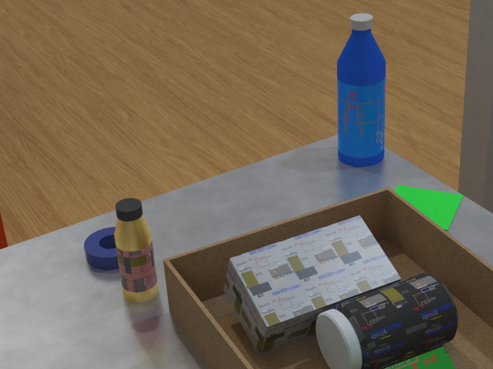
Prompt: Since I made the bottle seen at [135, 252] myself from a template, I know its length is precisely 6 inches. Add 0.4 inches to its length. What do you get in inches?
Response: 6.4 inches

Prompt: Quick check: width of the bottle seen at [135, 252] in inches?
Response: 1.9 inches

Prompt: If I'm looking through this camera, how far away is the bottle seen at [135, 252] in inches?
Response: 52.3 inches

